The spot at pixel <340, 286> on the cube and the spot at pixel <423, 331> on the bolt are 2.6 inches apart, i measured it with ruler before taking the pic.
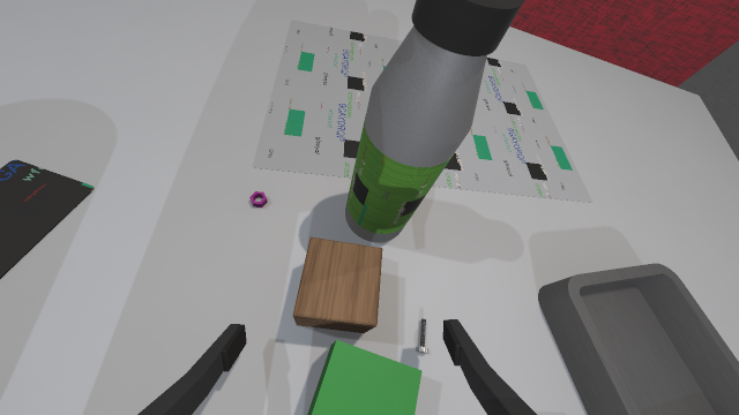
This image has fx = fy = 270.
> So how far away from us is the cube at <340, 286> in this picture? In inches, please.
5.2 inches
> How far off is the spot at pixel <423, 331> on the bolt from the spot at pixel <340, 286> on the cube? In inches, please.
2.6 inches
